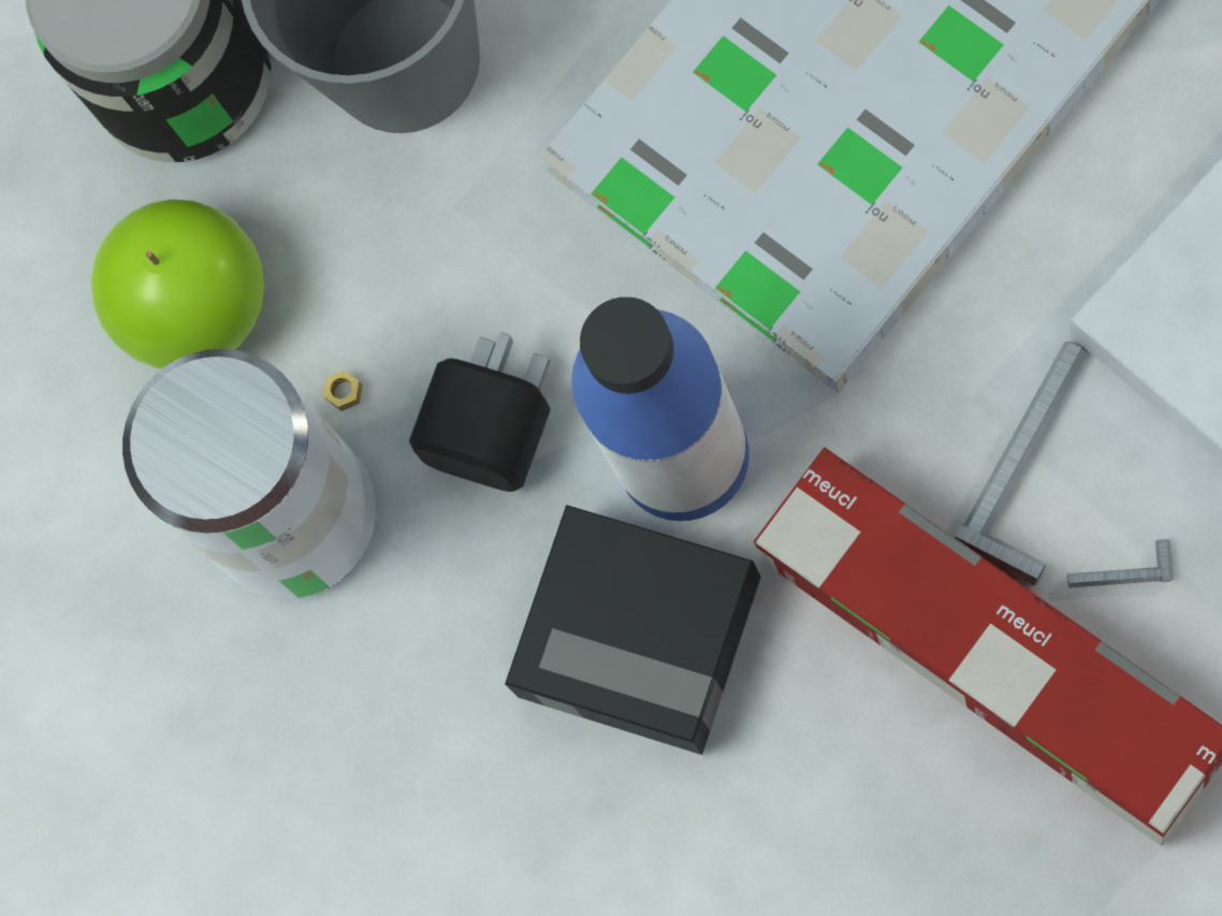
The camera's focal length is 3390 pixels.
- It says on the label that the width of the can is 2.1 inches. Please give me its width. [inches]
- 2.1 inches.
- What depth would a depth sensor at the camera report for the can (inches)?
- About 38.3 inches.
